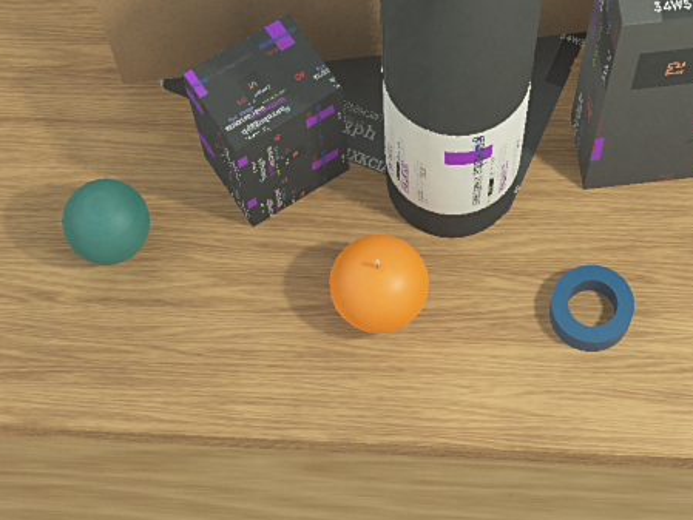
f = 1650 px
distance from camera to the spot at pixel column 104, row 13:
106.5 cm.
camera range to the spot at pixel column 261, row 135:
100.2 cm.
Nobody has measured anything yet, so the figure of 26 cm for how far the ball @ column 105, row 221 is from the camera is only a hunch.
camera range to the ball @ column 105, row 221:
105.6 cm.
